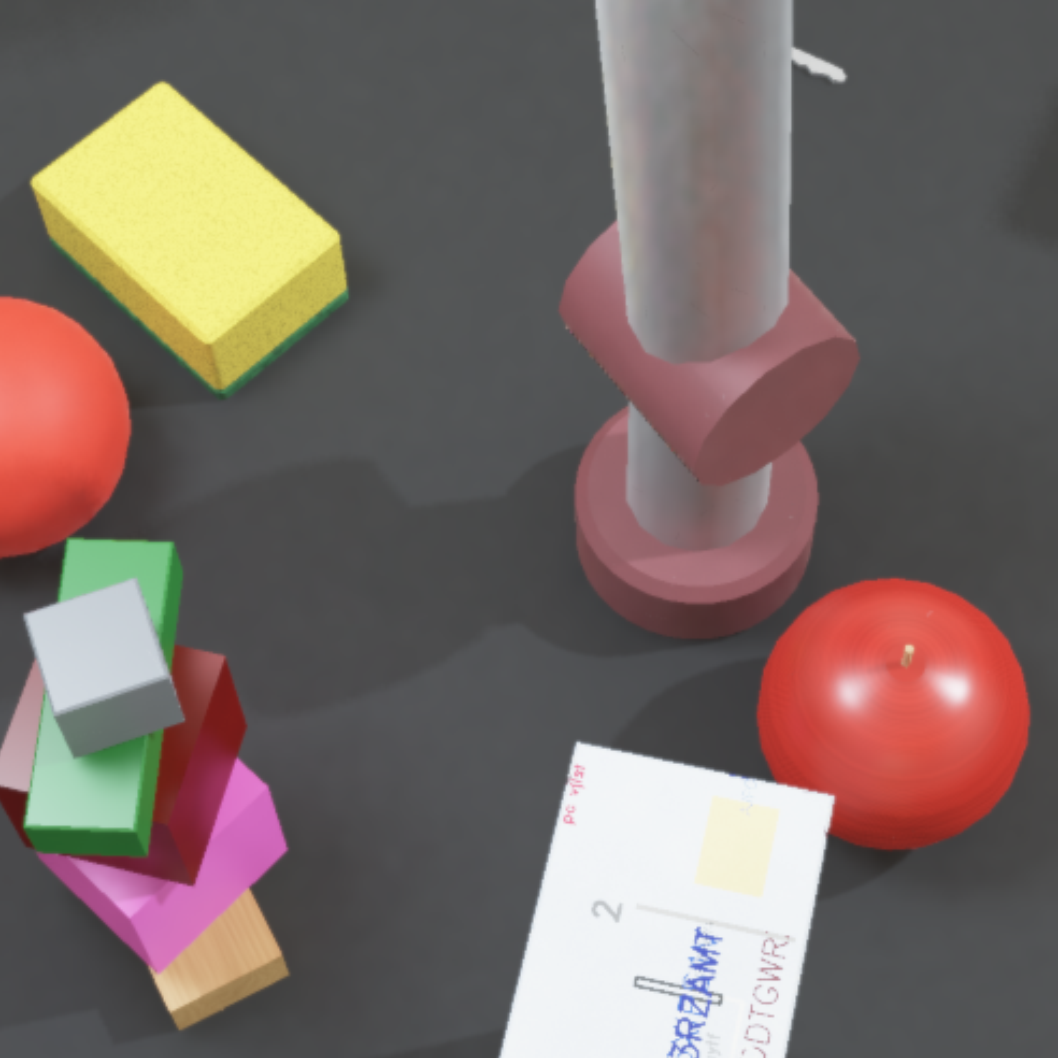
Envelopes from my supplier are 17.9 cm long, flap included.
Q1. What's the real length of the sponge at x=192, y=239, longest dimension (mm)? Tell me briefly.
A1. The longest visible dimension of the sponge at x=192, y=239 is 99 millimetres.

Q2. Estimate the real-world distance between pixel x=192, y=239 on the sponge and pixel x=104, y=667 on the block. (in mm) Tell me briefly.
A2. From pixel x=192, y=239 on the sponge to pixel x=104, y=667 on the block it is 250 millimetres.

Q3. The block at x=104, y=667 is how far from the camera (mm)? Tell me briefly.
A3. The camera sees the block at x=104, y=667 at a depth of 637 millimetres.

